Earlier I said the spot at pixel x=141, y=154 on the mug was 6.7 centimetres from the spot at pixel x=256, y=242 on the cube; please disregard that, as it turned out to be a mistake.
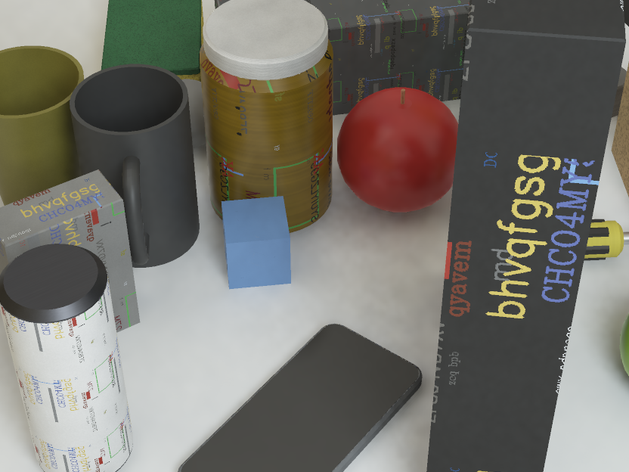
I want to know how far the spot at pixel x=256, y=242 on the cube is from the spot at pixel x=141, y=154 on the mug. 8.7 centimetres
